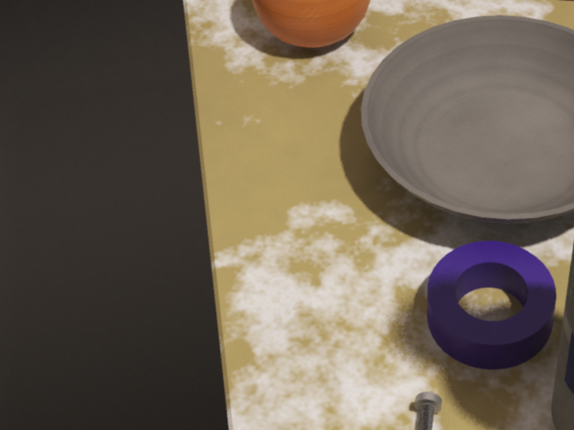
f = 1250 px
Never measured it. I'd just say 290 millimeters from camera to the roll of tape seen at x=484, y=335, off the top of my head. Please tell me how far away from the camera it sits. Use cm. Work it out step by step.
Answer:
Physical size ≈ 5.5 cm
Opposite edges: (427, 305), (555, 305)
Size in pixels = 555 − 427 = 128 px
Distance from the camera = focal length × physical size ÷ size in pixels = 1250 × 5.5 ÷ 128 = 53.7 cm
